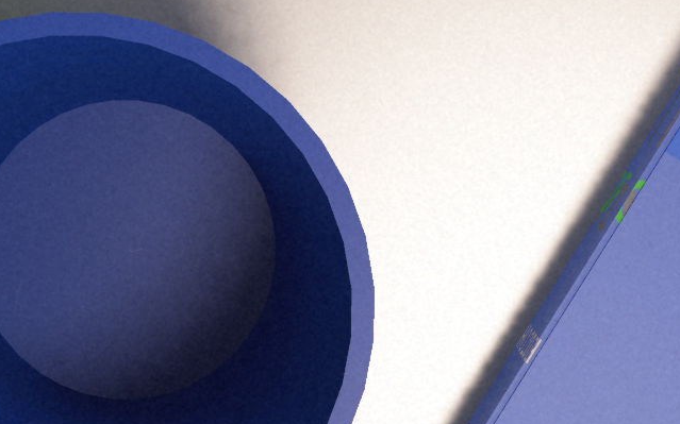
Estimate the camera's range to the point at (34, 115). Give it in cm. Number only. 41.1
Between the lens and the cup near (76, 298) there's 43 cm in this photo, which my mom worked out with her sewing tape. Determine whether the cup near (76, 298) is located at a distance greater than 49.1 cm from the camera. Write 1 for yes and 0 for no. 0
